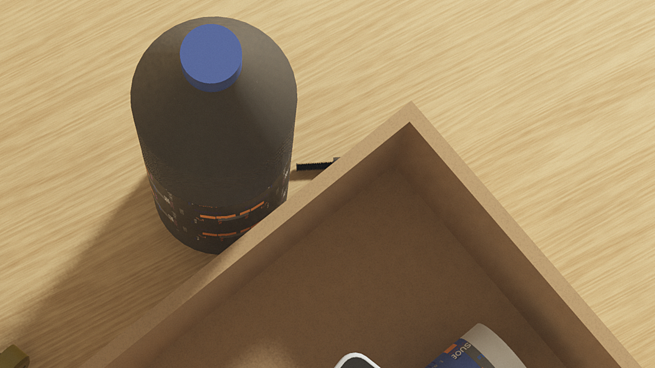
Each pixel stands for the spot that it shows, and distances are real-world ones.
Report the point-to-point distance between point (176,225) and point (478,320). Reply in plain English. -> A straight line from point (176,225) to point (478,320) would be 0.207 metres long.
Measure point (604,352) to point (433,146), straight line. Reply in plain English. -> The 3D distance between point (604,352) and point (433,146) comes to 0.157 metres.
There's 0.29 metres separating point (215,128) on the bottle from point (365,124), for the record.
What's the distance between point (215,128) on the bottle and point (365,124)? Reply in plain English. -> Going straight from point (215,128) on the bottle to point (365,124) covers 0.29 metres.
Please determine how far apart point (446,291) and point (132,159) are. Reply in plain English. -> Straight-line distance, point (446,291) to point (132,159): 0.223 metres.
